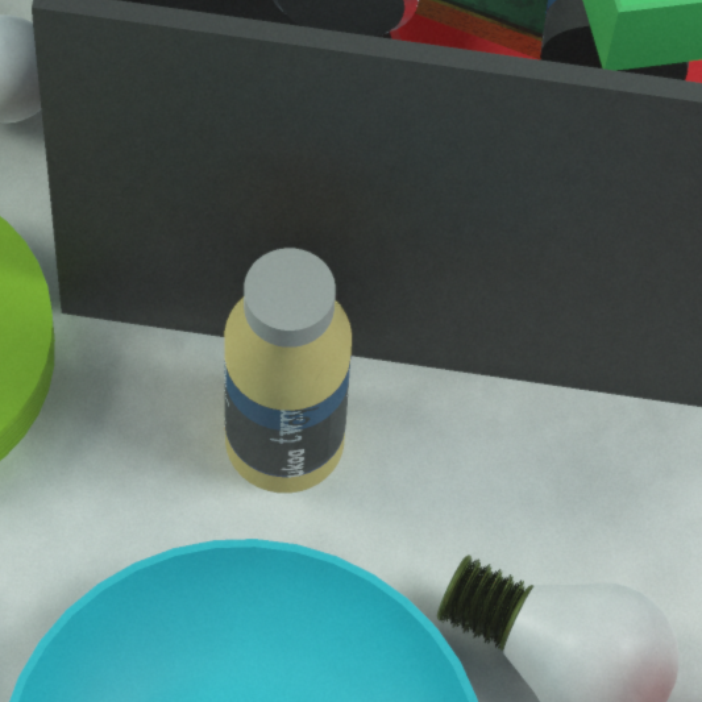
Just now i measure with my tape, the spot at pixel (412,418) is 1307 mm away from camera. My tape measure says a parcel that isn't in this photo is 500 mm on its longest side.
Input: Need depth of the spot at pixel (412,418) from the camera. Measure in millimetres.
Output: You said it's 1307 mm.
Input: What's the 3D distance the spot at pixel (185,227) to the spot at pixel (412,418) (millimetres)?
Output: I get 122 mm.
